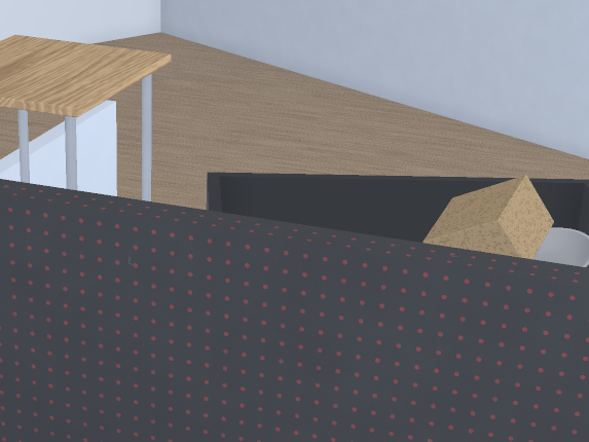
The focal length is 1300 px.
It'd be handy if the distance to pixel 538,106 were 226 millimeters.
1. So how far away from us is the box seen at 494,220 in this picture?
1129 millimeters
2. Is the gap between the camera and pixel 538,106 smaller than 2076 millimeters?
No
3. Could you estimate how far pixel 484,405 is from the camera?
528 millimeters
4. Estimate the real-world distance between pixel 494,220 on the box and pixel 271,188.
273 millimeters
